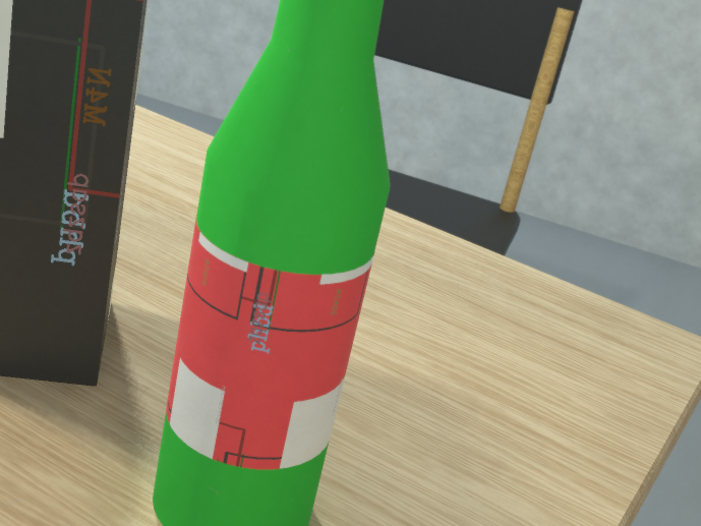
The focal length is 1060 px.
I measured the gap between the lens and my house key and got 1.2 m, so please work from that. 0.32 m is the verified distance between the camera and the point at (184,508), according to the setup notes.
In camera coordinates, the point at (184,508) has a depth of 0.32 m.
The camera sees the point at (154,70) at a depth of 2.956 m.
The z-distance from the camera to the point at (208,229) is 0.287 m.
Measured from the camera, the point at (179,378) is 0.31 m away.
